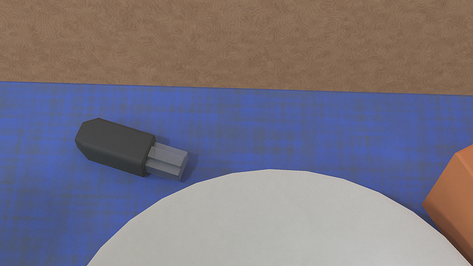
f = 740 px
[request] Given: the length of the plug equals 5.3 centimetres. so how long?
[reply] 5.3 centimetres
